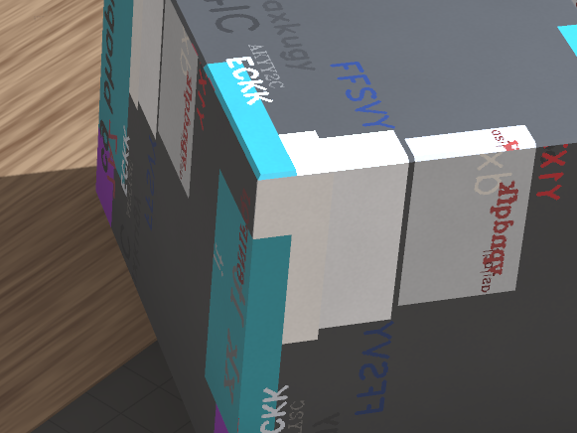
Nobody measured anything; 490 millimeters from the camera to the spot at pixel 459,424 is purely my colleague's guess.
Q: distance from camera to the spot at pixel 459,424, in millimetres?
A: Roughly 654 millimeters
